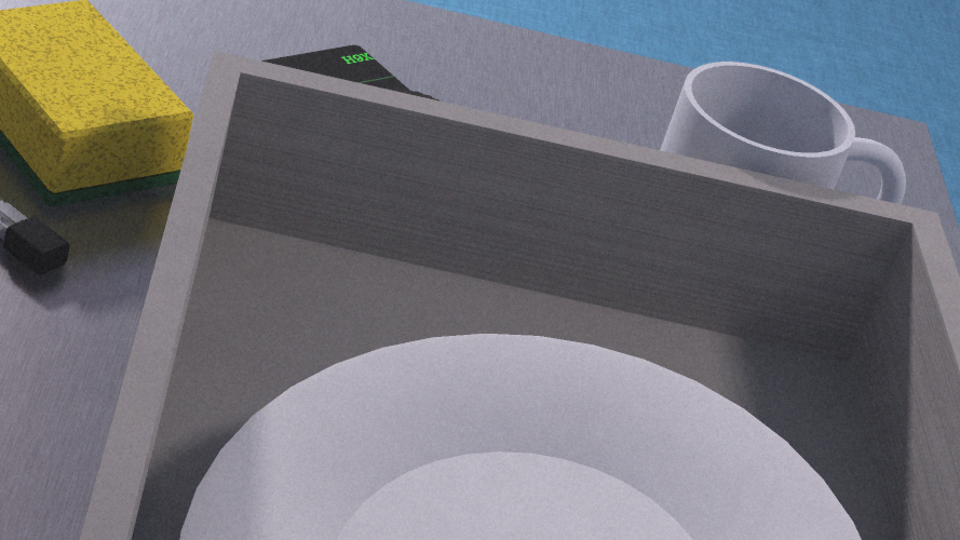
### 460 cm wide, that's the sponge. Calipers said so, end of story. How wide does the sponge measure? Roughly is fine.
460 cm can't be right. It looks like about 7 cm.

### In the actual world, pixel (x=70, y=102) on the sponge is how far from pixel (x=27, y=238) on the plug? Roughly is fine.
7 cm.

